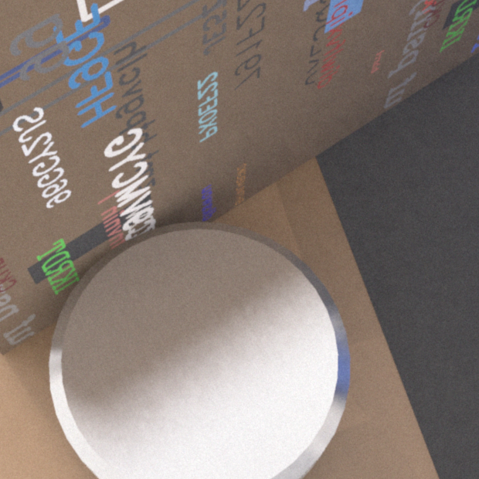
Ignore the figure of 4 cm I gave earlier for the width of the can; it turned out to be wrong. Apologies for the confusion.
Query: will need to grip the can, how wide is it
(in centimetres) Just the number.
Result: 8.4
